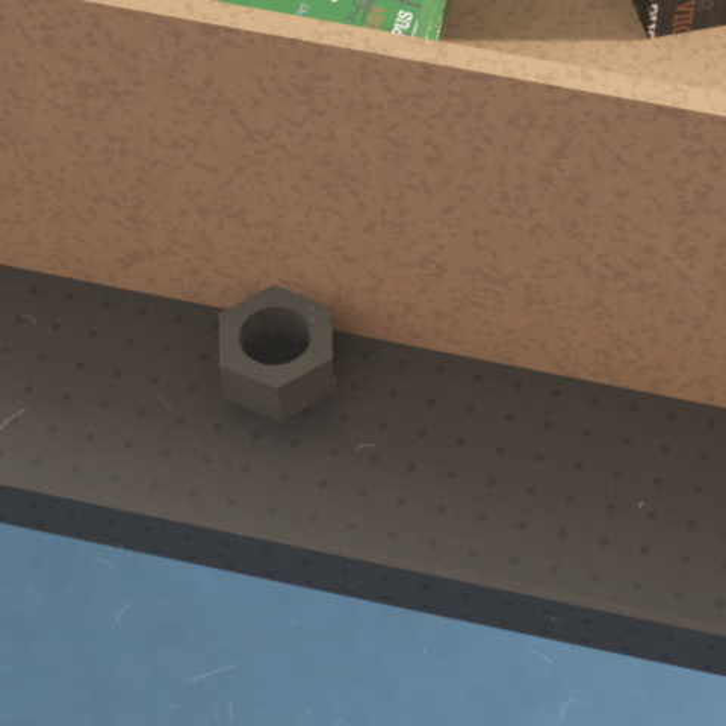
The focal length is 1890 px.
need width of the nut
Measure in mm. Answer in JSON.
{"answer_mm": 32}
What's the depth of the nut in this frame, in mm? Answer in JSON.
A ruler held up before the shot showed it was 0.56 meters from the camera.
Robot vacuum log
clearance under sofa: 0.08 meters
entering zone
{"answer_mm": 560}
